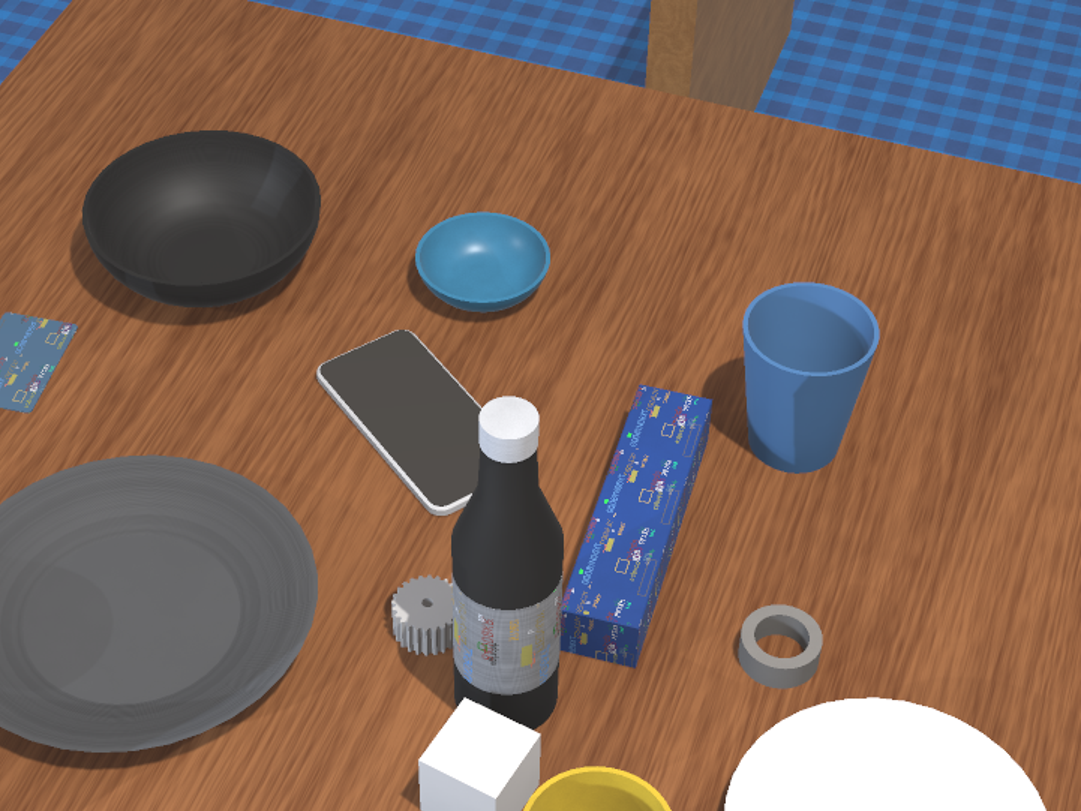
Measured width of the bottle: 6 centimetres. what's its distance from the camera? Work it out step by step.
Real span ≈ 6.0 cm (as stated)
Edges: (452, 562), (562, 562)
Apparent span = 562 − 452 = 110 px
Focal length ≈ 2090 px
Distance from the camera = focal length × real span ÷ apparent span = 2090 × 6.0 ÷ 110 = 114.0 cm
